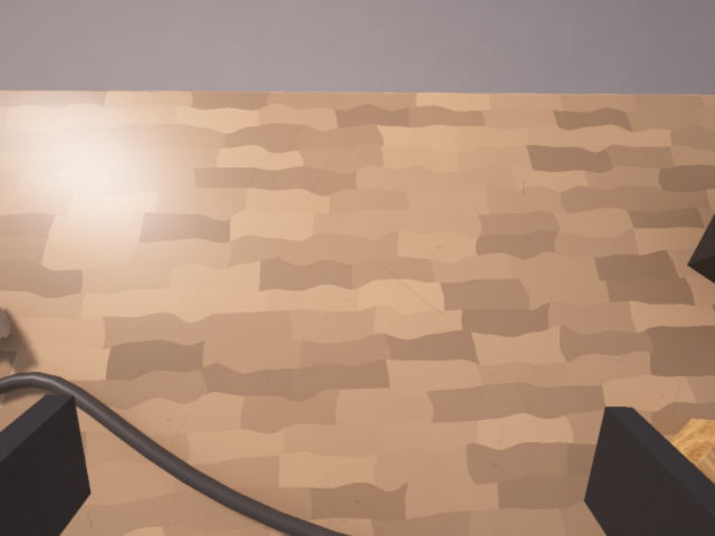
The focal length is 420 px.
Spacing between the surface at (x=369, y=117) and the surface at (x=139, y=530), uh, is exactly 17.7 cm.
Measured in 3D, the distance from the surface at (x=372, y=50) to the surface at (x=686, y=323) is 92.3 cm.
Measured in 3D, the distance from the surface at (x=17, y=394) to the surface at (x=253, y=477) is 8.7 cm.
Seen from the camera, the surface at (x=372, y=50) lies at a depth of 93.7 cm.
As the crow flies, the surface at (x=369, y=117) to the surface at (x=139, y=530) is 17.7 cm.
